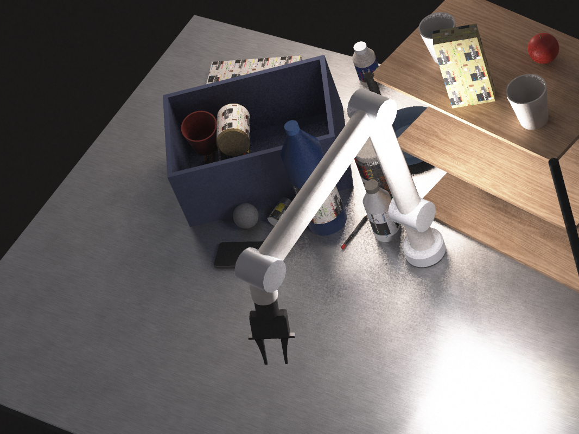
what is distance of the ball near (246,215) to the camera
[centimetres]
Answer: 498 centimeters
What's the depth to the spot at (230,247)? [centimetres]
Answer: 498 centimeters
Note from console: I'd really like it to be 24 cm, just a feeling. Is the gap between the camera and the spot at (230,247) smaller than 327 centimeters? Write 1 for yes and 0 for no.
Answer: 0
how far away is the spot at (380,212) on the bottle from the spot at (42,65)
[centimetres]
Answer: 230 centimeters
